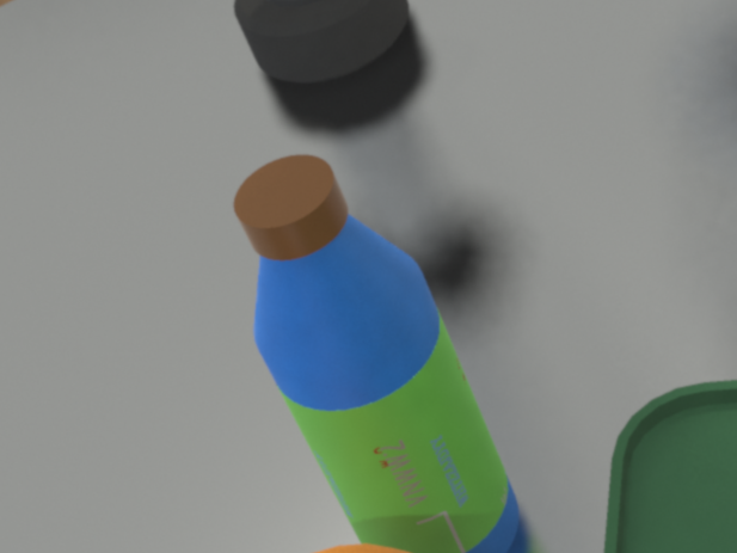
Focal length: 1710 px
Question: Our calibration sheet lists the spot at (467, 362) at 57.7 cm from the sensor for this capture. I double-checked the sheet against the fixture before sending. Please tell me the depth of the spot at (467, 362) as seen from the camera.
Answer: Based on your figure, 57.7 cm.

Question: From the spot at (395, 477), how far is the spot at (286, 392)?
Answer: It comes to 4 cm.

